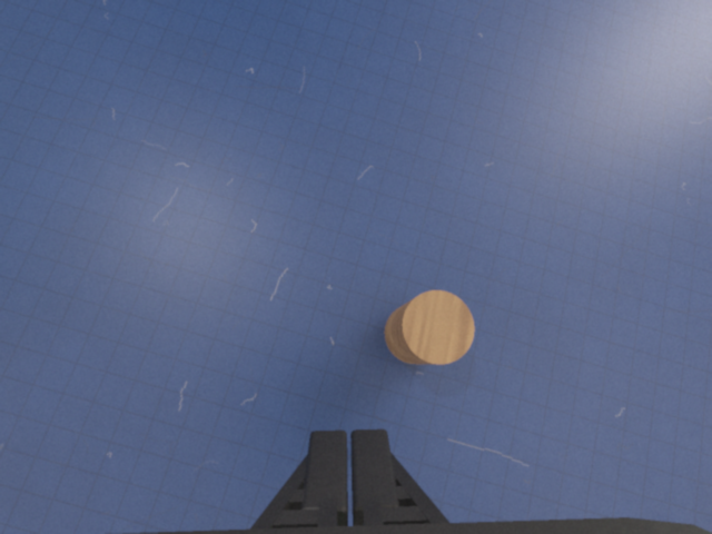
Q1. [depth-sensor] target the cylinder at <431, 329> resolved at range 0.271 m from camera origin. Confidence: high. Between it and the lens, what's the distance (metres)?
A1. 0.271 m

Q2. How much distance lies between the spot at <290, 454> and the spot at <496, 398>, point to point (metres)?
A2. 0.16 m

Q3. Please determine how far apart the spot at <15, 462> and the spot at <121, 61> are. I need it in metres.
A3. 0.313 m

